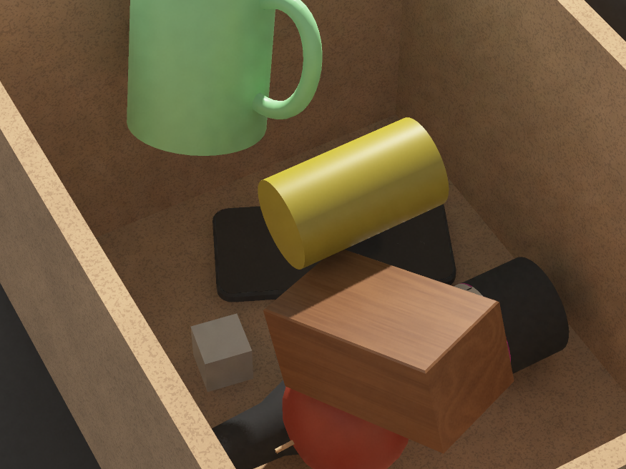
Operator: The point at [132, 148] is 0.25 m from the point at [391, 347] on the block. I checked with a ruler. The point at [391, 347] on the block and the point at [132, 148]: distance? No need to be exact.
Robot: 0.25 m
